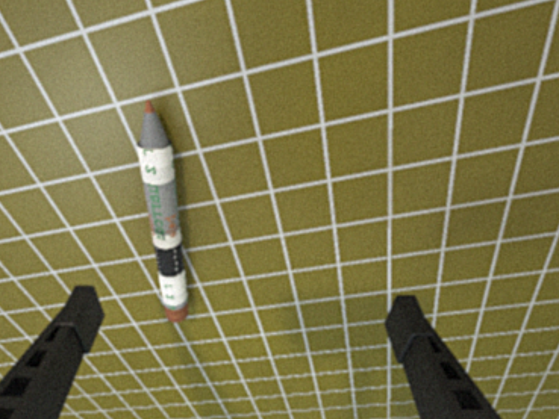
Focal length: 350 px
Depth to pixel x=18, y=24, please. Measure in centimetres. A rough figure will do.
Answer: 10 centimetres.
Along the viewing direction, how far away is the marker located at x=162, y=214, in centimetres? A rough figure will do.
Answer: 13 centimetres.
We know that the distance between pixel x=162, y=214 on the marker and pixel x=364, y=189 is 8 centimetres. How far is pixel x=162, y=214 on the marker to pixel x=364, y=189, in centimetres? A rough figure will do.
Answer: 8 centimetres.
